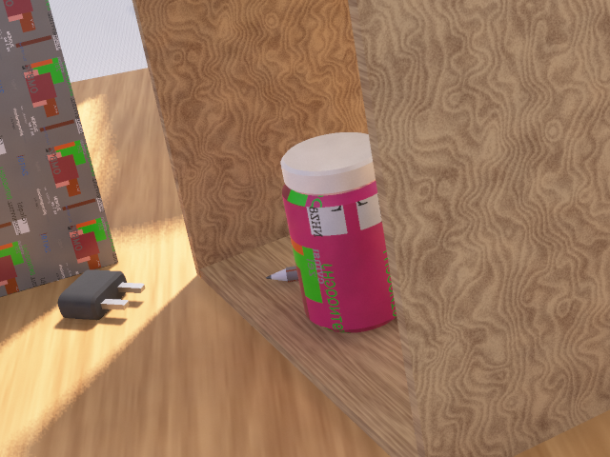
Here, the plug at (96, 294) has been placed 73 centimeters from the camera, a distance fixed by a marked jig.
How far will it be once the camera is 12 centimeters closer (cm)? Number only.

61

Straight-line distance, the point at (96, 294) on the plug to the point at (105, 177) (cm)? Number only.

24.6

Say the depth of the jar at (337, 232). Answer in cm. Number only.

62.2

